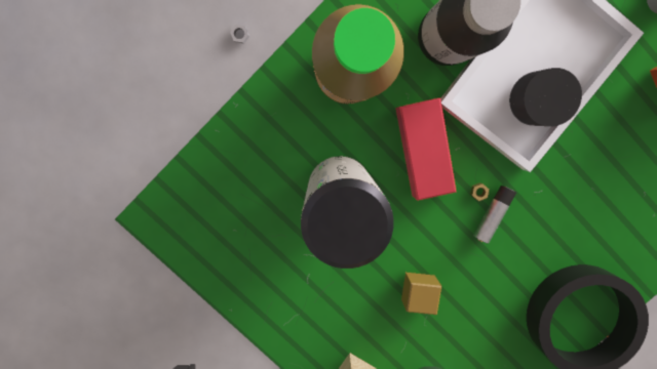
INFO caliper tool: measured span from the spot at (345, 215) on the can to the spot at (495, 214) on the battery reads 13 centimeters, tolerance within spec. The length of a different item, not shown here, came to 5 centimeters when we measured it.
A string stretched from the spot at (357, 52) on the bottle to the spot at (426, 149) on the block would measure 11 centimeters.
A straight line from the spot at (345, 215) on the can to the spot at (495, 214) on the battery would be 13 centimeters long.
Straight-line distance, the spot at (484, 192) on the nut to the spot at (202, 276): 19 centimeters.
